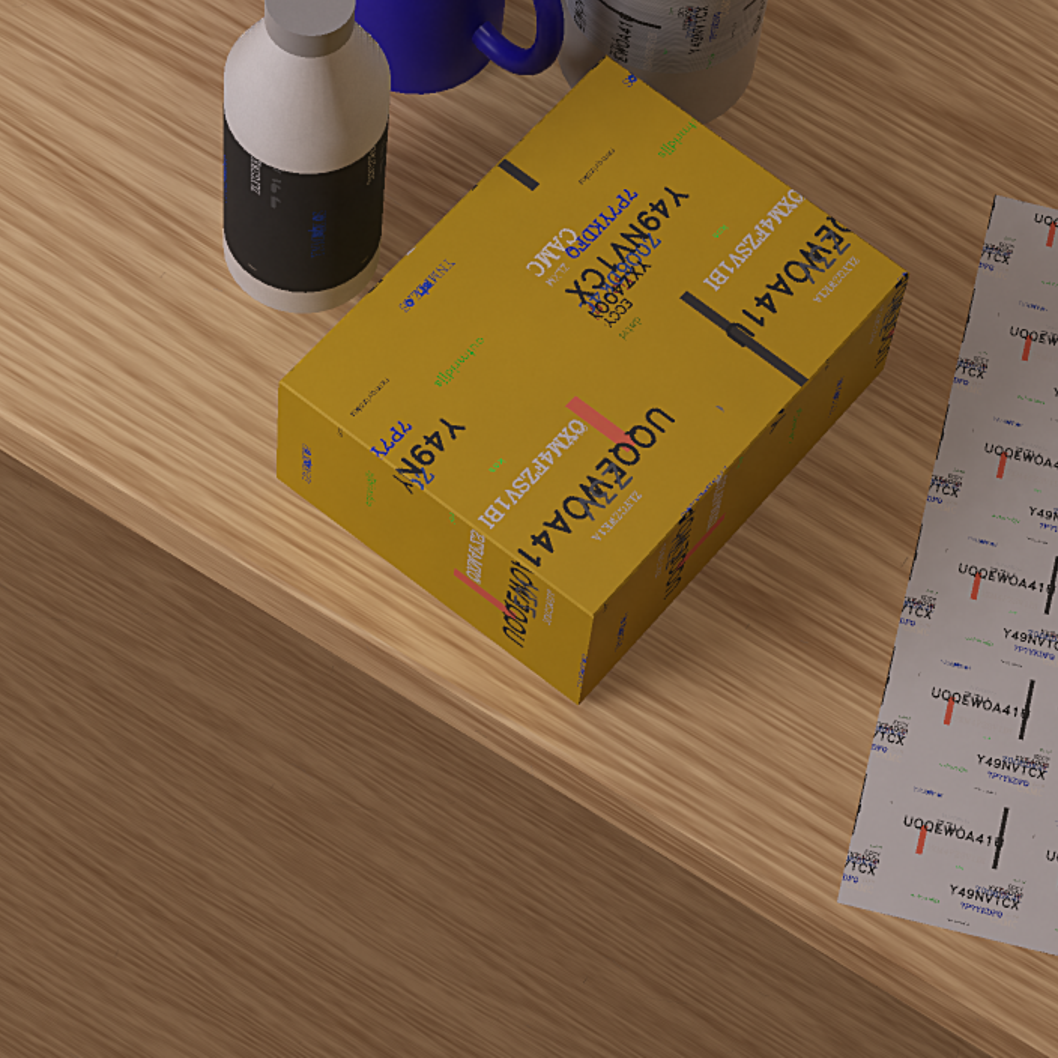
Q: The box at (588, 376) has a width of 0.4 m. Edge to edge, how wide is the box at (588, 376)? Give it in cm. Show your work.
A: Real size = 40.0 cm (from the question)
There's nothing to calculate: the width is 40.0 cm.
